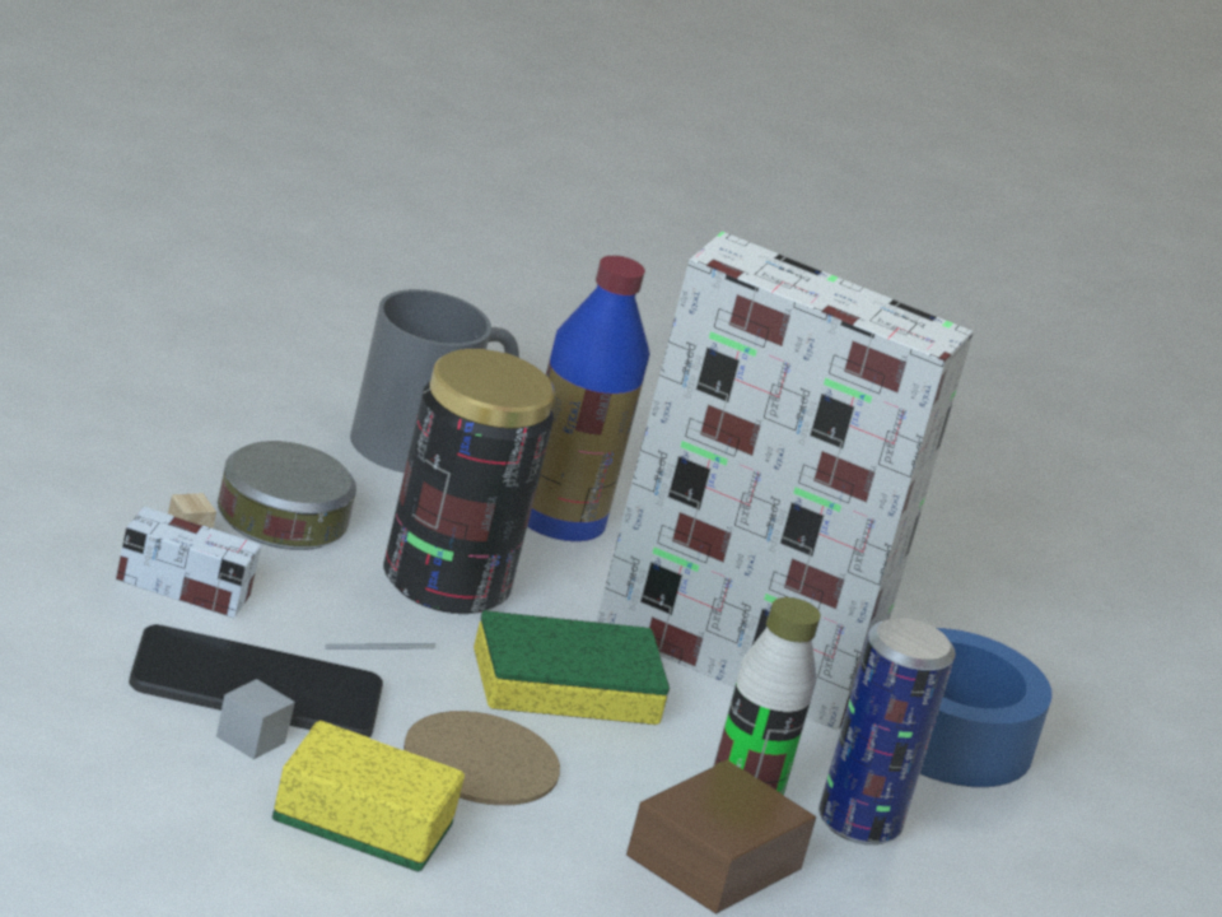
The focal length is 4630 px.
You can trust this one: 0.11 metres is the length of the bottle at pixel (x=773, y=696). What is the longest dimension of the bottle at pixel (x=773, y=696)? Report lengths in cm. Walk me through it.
Actual span = 11.0 cm, as given
So the length is 11.0 cm.
